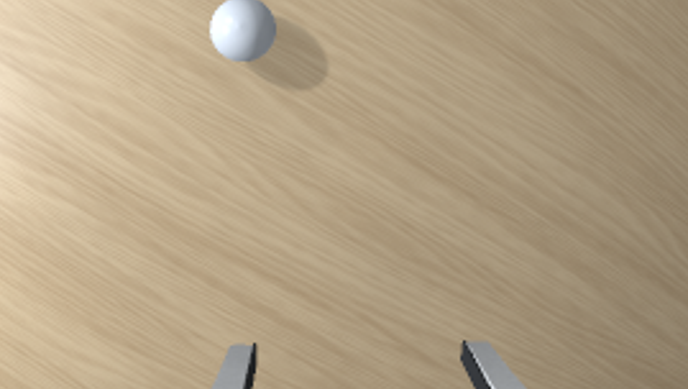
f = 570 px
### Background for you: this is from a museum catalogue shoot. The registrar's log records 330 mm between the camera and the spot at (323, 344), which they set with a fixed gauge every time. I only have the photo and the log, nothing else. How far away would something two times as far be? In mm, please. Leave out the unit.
660

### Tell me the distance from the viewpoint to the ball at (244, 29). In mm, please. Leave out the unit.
259

